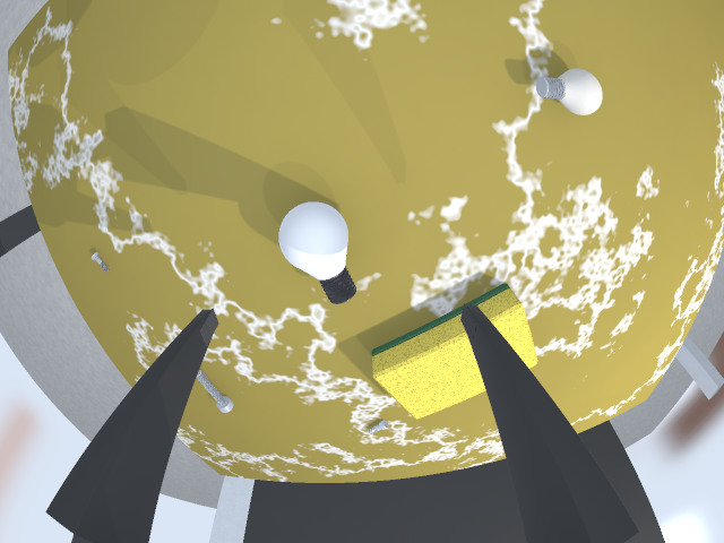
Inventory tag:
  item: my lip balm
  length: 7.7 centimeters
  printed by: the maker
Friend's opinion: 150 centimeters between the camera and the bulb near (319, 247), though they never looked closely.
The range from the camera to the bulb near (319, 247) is 13.1 centimeters.
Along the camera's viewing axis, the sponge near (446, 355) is 17.6 centimeters out.
